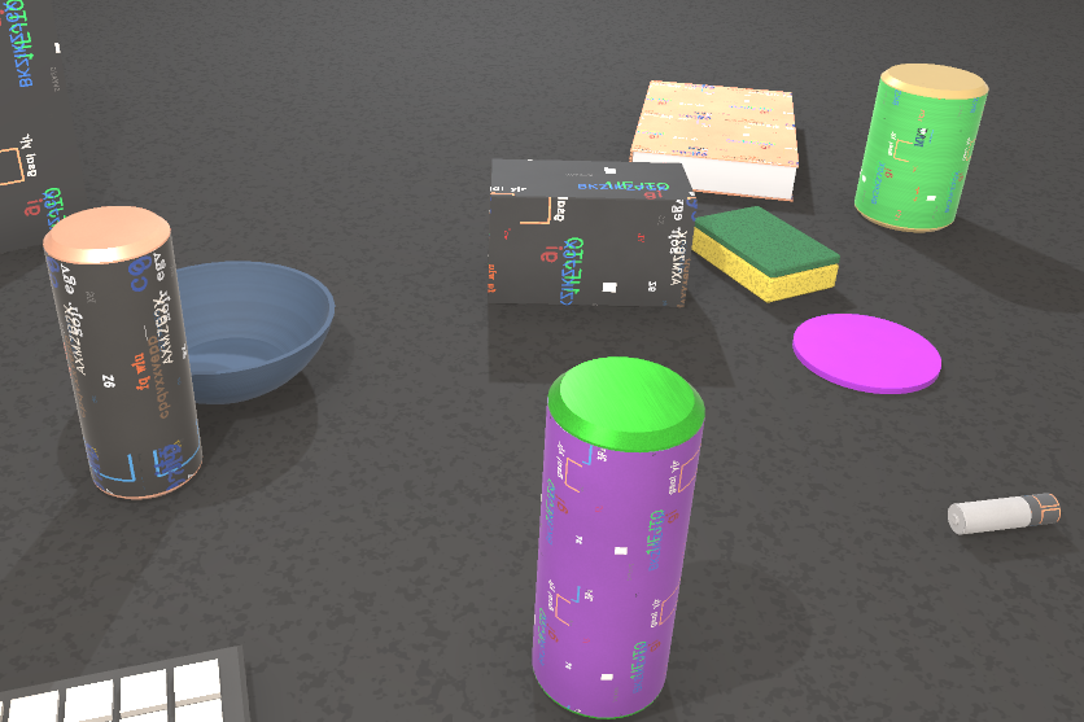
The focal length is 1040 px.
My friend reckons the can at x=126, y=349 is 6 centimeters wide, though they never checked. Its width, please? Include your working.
Distance from the camera ~ 47.1 cm
Endpoints: (68, 364), (186, 340)
Size in pixels = sqrt((186 - 68)**2 + (364 - 340)**2) = 120 px
Actual size = distance from the camera * size in pixels / focal length = 47.1 * 120 / 1040 = 5.4 cm
